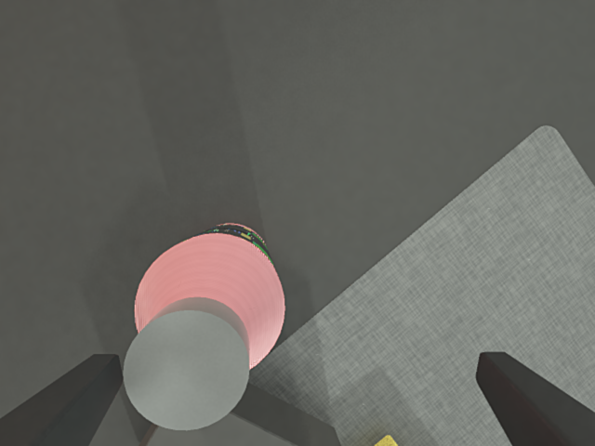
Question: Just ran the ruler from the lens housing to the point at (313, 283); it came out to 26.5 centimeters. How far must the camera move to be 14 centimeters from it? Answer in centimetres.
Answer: It works out to 12.5 centimeters.

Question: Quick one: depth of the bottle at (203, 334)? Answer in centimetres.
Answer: 8.6 centimeters from the camera.

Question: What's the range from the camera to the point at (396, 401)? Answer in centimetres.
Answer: That's 27.7 centimeters.

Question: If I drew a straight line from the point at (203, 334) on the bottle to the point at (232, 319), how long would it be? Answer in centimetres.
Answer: It comes to 0.9 centimeters.

